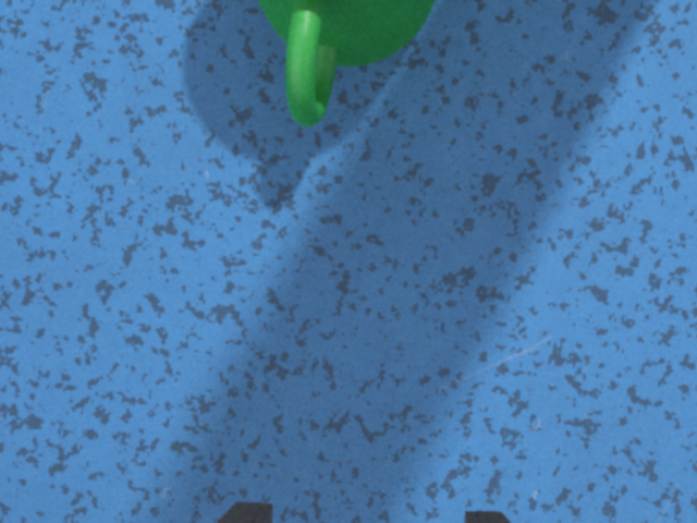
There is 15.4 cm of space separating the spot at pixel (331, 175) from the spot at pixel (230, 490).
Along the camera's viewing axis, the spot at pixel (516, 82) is 29.5 cm out.
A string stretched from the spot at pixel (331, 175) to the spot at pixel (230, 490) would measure 15.4 cm.
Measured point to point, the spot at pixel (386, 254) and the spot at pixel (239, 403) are 9.7 cm apart.
